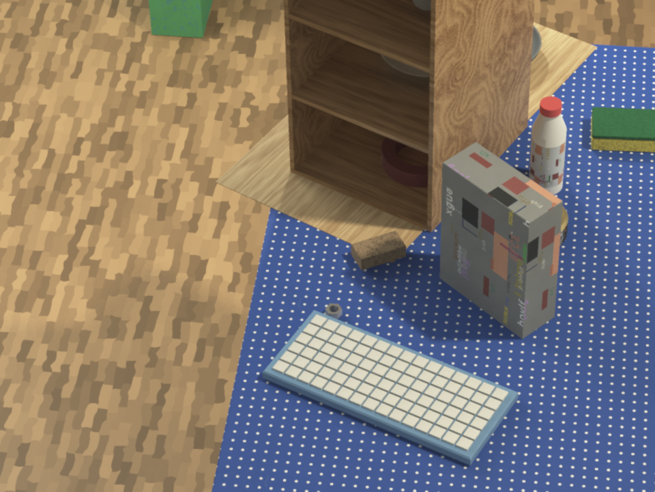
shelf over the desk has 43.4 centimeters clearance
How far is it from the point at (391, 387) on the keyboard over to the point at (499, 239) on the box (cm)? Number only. 23
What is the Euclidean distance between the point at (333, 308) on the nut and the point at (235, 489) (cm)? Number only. 33
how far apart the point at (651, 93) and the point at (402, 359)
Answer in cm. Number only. 67
